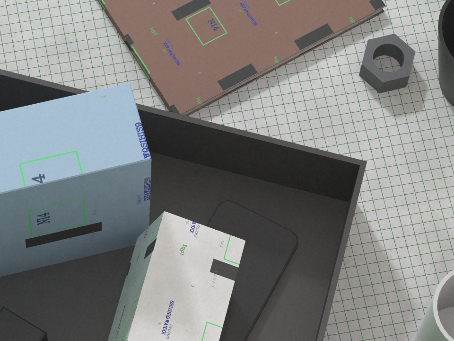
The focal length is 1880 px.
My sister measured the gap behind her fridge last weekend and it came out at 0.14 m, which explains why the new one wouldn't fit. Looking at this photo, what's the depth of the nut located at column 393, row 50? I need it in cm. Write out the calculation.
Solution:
Actual size ≈ 3.8 cm
Endpoints: (363, 57), (411, 69)
Size in pixels = sqrt((411 - 363)^2 + (69 - 57)^2) = 49 px
Depth = focal length * actual size / size in pixels = 1880 * 3.8 / 49 = 145.8 cm
